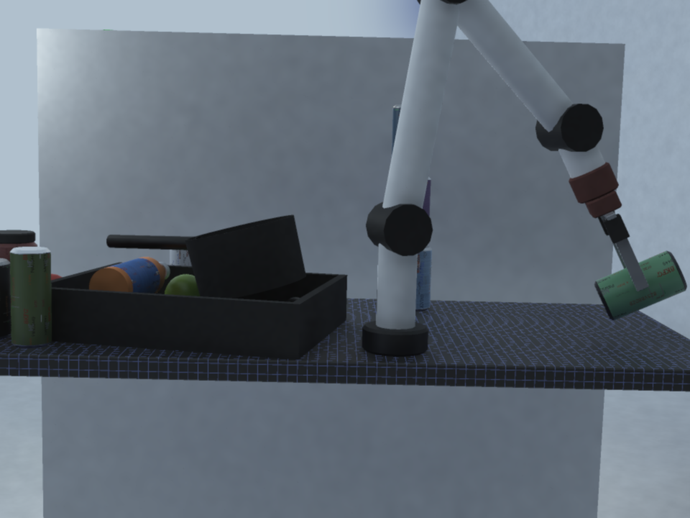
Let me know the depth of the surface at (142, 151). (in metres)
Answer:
1.92
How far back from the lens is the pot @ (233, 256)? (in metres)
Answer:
1.39
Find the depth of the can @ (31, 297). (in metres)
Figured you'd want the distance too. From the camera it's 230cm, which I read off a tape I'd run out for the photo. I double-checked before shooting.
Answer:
2.3
